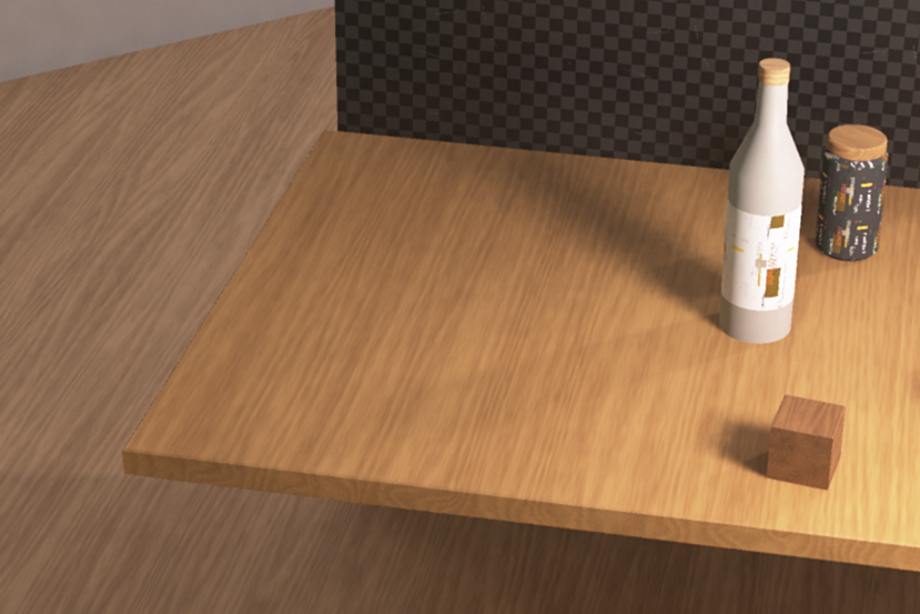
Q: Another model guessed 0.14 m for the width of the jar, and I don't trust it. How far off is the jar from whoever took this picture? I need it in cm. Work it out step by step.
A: Physical size ~ 6.9 cm
Edge pixels: (820, 189), (883, 196)
Size in the image = sqrt((883 - 820)**2 + (196 - 189)**2) = 63 px
Focal length ~ 2180 px
Depth = focal length * physical size / size in the image = 2180 * 6.9 / 63 = 238.8 cm
